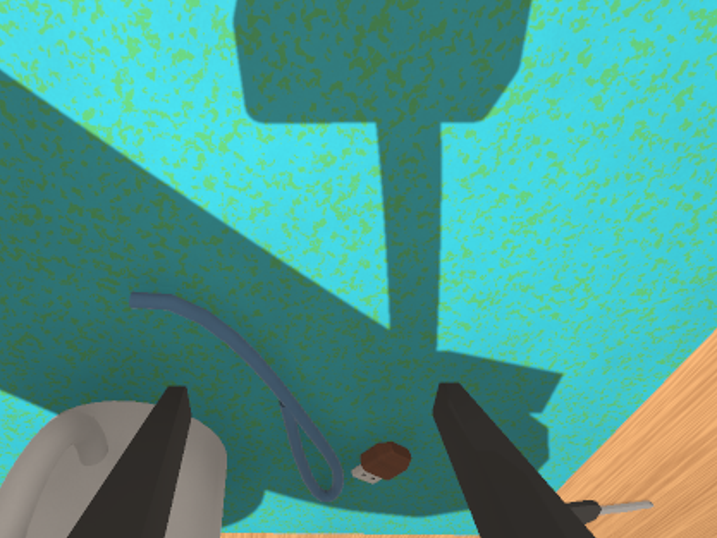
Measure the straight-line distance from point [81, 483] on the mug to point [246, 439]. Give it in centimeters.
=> 7 cm
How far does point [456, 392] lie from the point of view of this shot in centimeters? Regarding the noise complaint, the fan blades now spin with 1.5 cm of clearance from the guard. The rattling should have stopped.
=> 14 cm
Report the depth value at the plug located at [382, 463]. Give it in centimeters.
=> 18.9 cm
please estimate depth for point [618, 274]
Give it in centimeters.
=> 15.5 cm
